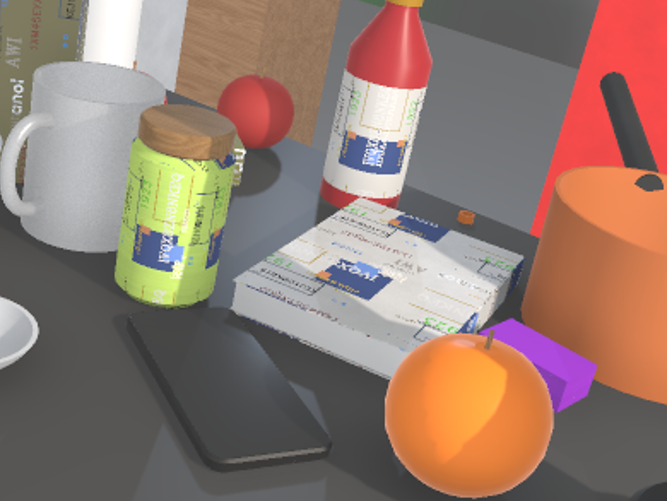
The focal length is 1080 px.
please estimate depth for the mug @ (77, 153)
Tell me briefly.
0.686 m or so.
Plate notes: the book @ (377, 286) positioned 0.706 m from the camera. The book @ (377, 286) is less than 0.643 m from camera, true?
No.
